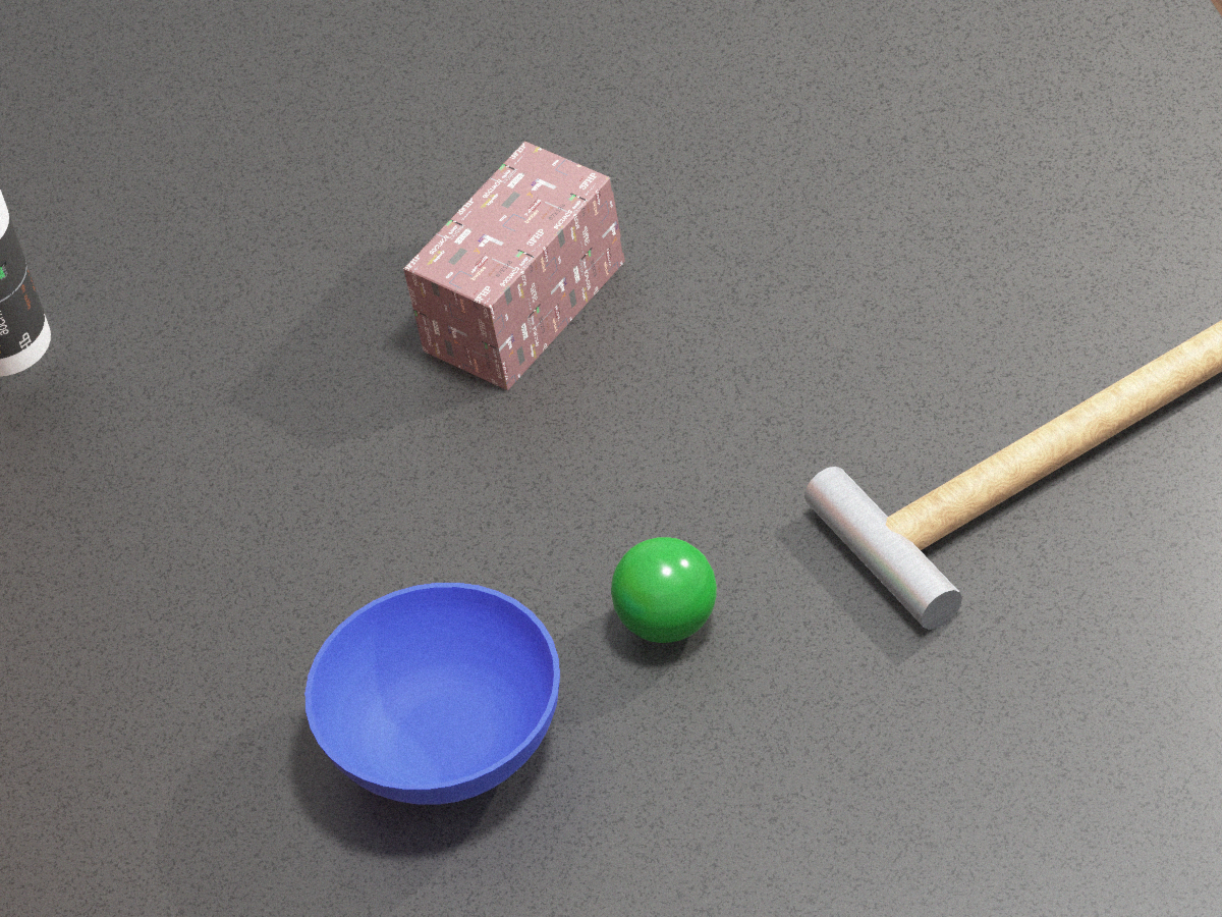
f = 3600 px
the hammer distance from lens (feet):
6
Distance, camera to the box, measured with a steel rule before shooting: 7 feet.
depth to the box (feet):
7
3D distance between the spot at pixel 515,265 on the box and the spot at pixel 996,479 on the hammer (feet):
1
